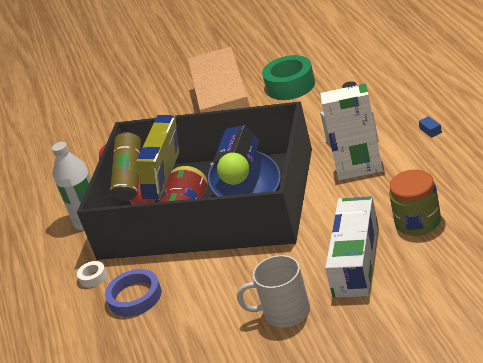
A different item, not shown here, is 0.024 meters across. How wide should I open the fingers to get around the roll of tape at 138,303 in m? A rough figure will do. 0.1
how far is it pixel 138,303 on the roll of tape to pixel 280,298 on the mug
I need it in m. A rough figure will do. 0.3
